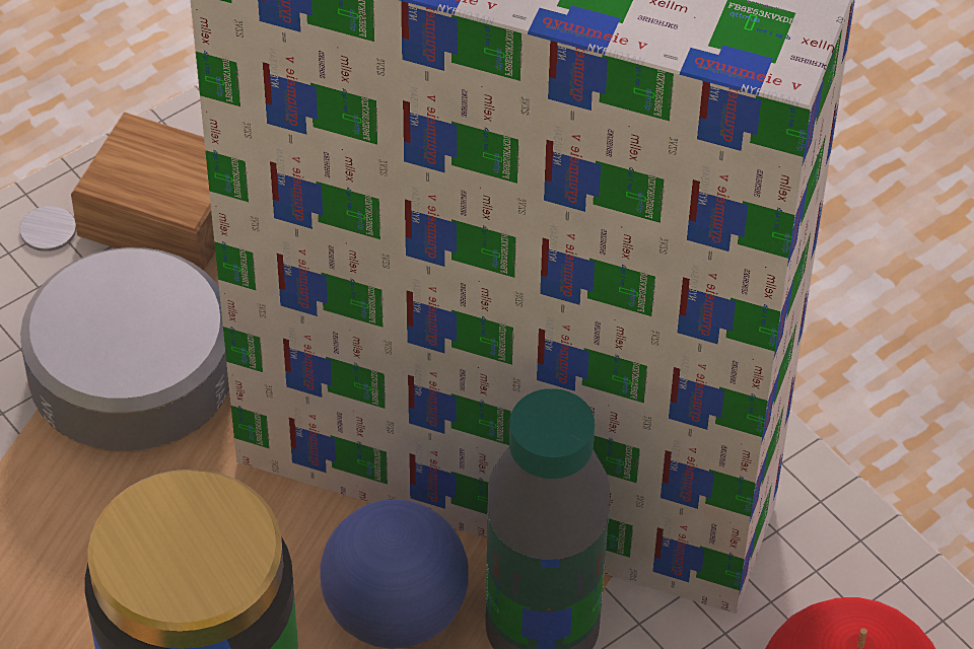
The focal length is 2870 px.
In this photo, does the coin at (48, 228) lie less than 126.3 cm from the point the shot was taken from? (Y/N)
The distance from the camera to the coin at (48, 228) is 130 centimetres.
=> N
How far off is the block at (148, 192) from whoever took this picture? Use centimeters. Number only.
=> 127.4
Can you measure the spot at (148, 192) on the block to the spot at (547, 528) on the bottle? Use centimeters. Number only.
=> 29.3
